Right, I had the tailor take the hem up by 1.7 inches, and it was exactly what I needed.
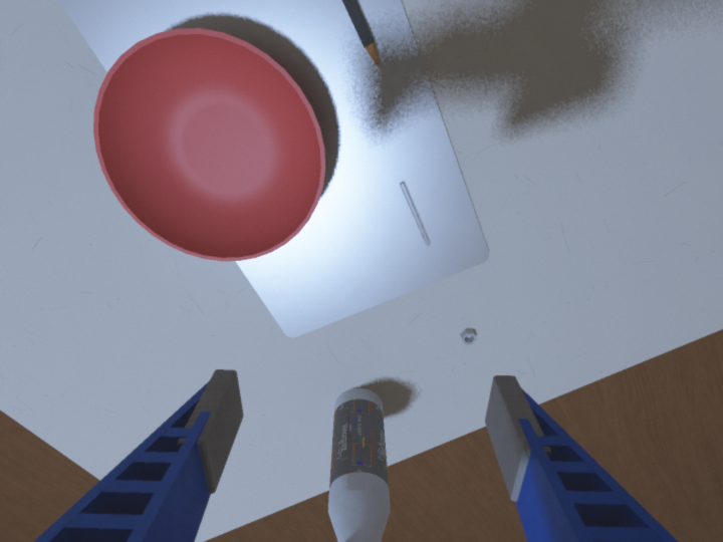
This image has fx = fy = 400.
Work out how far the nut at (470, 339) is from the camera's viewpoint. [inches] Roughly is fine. 15
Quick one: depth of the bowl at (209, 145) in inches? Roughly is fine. 12
